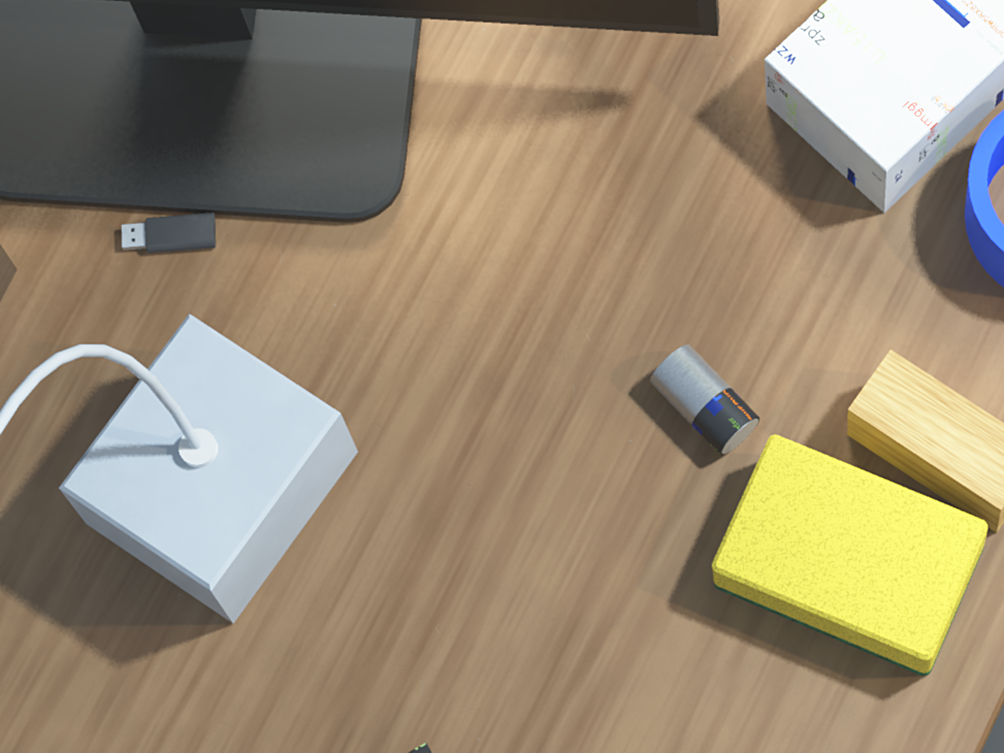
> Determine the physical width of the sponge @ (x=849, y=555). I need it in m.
0.08
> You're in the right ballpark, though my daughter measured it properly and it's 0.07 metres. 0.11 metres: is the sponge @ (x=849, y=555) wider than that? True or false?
false
